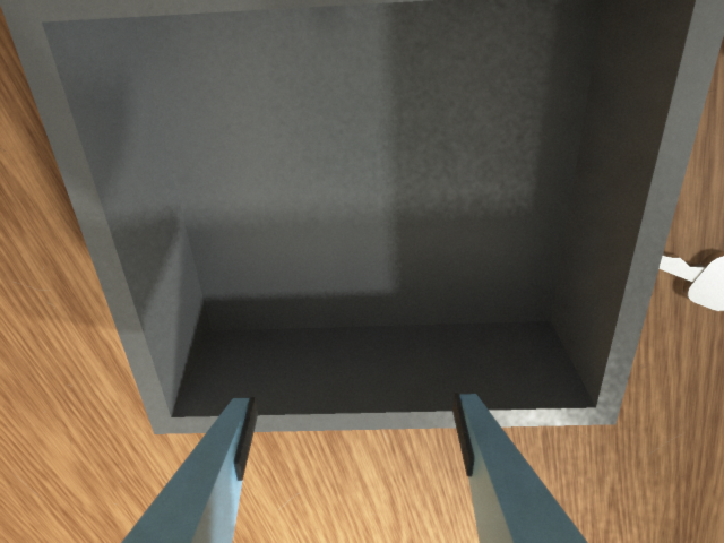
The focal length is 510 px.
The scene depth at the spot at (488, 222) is 188 millimetres.
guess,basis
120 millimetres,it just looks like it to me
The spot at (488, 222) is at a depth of 188 millimetres.
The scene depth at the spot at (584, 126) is 168 millimetres.
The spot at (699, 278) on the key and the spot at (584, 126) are 82 millimetres apart.
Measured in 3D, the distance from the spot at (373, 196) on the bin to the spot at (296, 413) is 81 millimetres.
